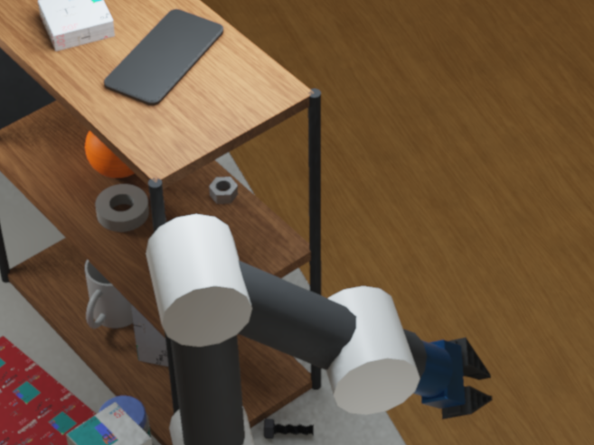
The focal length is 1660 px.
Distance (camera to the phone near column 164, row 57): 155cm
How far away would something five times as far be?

775cm

